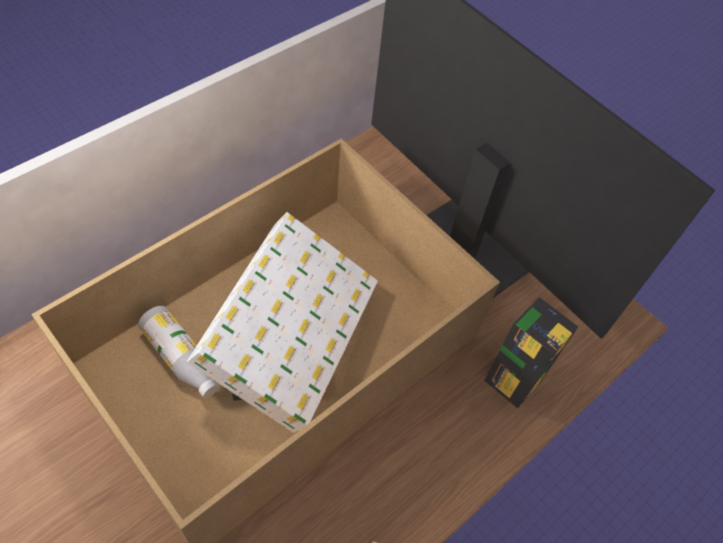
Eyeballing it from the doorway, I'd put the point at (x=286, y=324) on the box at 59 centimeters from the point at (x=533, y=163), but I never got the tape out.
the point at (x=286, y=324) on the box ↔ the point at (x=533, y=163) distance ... 46 centimeters
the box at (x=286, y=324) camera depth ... 111 centimeters
